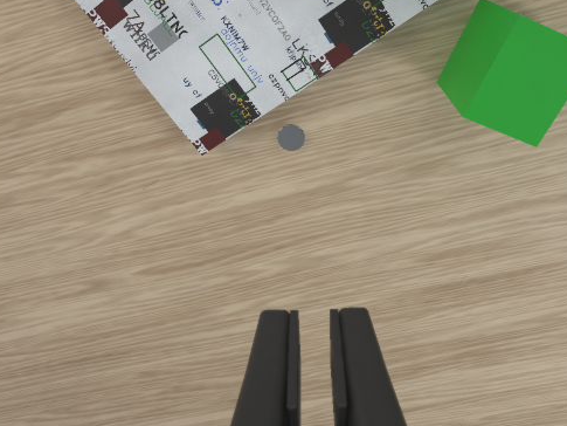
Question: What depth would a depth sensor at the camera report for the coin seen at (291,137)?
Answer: 37.4 cm

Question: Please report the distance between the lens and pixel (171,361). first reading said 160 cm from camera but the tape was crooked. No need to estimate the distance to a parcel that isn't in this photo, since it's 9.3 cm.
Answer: 48.6 cm

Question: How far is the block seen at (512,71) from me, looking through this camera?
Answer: 27.4 cm

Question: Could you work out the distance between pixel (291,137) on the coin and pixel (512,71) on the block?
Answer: 15.3 cm

